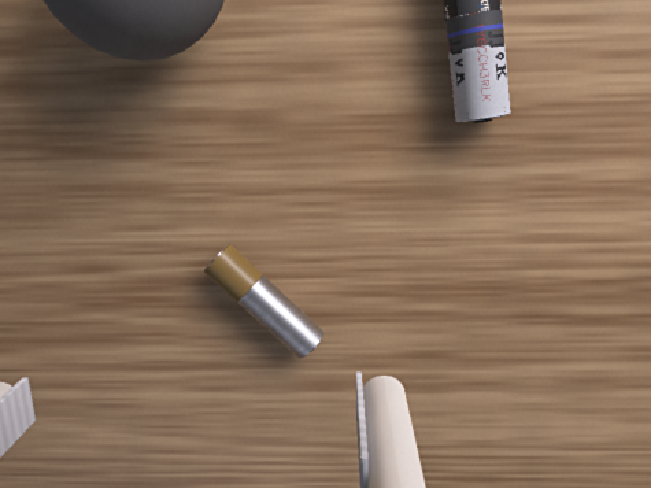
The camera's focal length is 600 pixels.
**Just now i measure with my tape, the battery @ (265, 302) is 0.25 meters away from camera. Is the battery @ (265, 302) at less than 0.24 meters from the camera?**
no

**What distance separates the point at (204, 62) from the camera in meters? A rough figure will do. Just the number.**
0.24

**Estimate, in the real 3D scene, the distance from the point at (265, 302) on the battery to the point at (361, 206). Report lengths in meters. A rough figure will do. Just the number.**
0.06

